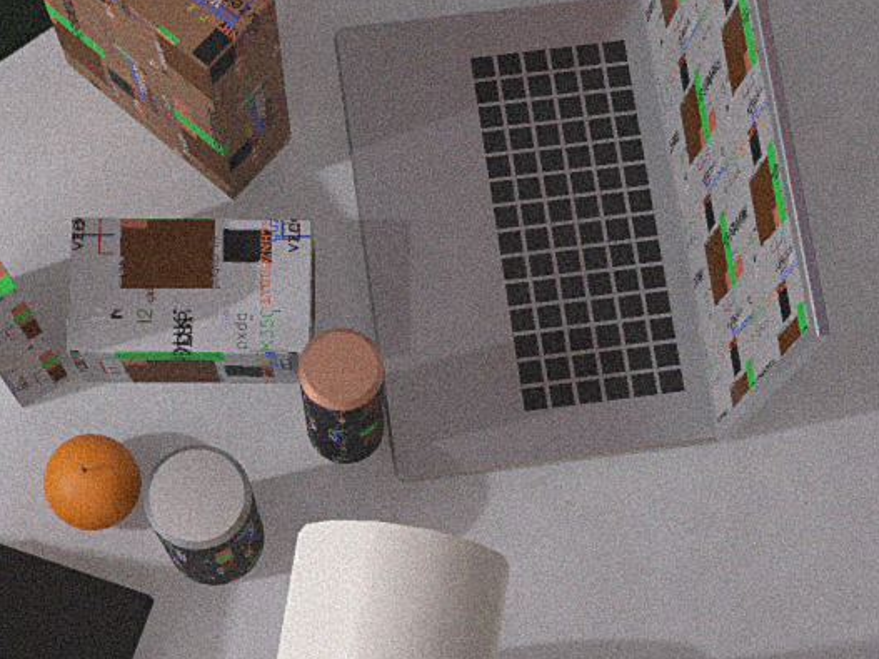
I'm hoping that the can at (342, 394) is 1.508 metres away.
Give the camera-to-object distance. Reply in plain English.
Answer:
It's roughly 1.076 metres from the lens.
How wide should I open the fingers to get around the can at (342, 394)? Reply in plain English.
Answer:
I'd say 0.051 metres.
